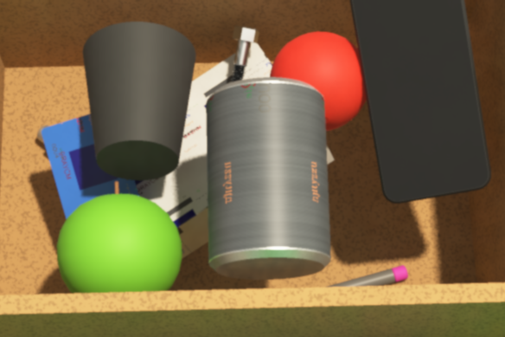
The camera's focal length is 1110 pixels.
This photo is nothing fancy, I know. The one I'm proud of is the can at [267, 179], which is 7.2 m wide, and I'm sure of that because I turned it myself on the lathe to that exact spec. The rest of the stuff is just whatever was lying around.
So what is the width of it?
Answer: That 7.2 m doesn't fit this picture. I'd estimate 7.2 cm.
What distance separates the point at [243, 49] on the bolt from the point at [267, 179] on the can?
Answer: 16.7 cm
